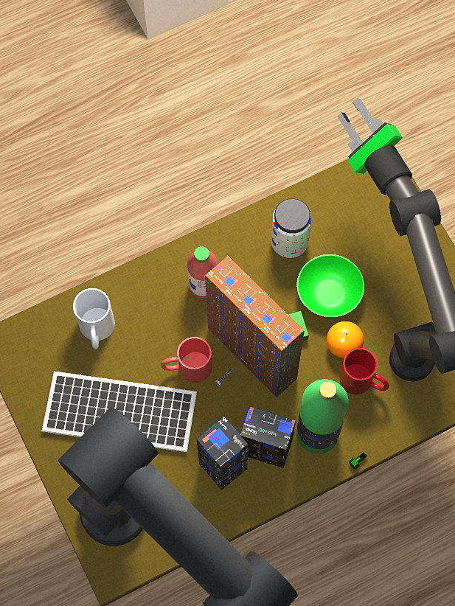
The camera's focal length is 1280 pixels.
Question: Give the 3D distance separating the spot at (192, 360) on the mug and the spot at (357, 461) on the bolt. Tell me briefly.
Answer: Just about 0.4 m.

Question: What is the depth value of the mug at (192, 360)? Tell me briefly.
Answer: 2.68 m, roughly.

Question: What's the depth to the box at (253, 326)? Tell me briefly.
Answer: It's about 2.4 m away.

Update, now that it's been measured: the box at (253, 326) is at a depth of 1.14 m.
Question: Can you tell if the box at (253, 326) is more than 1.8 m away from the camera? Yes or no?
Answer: no

